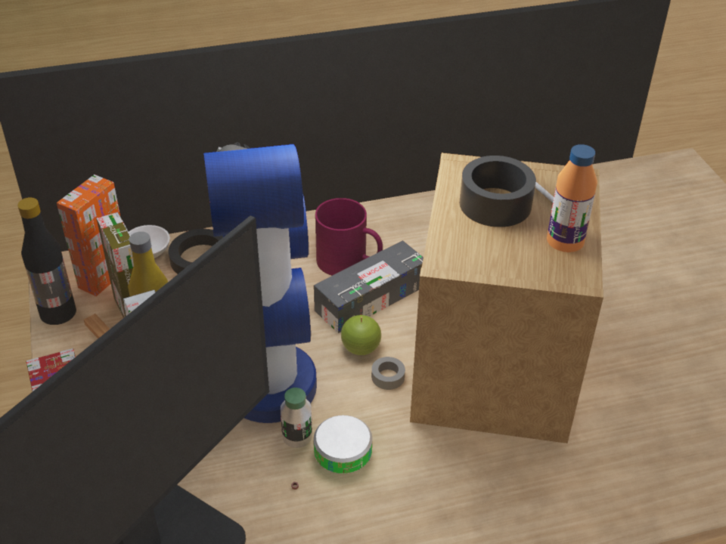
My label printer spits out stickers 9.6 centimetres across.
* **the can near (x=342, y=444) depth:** 138.3 centimetres
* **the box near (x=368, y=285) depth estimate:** 159.5 centimetres
